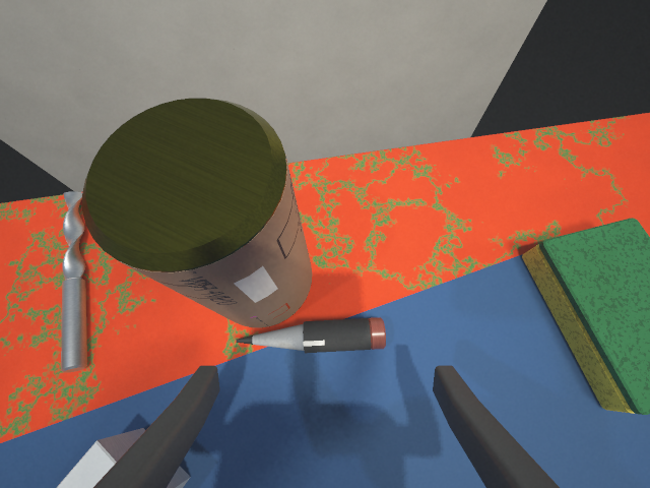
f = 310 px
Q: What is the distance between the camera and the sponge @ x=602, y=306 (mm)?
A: 171 mm.
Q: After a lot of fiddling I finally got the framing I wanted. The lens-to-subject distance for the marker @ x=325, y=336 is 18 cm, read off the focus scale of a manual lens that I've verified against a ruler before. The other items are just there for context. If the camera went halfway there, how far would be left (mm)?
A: 90 mm.
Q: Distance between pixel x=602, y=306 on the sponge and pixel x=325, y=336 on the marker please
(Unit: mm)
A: 154 mm.
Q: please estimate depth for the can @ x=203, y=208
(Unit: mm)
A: 94 mm.
